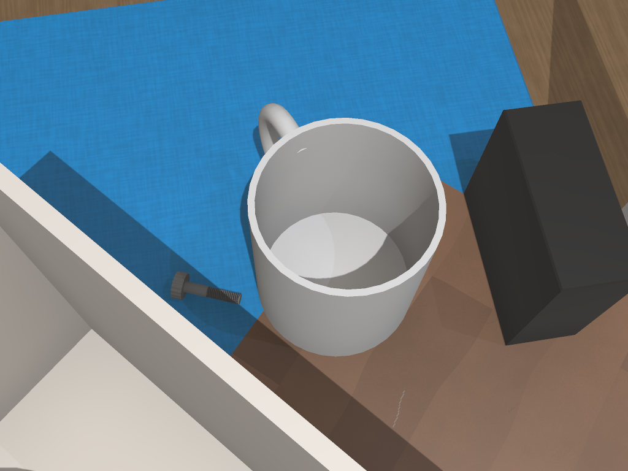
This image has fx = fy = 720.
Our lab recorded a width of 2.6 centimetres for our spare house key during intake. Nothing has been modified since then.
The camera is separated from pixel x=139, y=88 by 44 centimetres.
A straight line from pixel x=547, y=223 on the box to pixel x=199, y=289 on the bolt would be 18 centimetres long.
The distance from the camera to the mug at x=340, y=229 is 40 centimetres.
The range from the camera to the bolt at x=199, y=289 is 38 centimetres.
